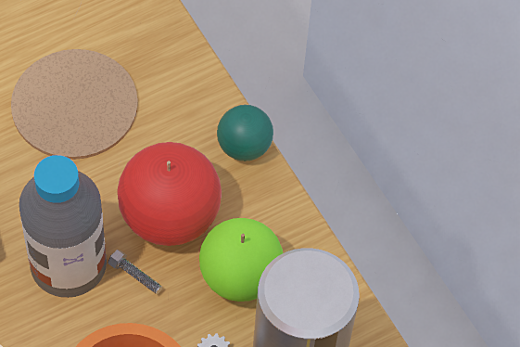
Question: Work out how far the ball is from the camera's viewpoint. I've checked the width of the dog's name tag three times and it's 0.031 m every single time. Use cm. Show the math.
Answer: True span ~ 4.2 cm
Edge pixels: (217, 133), (272, 133)
Span in the image = 272 - 217 = 55 px
Focal length ~ 1670 px
Distance from the camera = focal length * true span / span in the image = 1670 * 4.2 / 55 = 127.5 cm
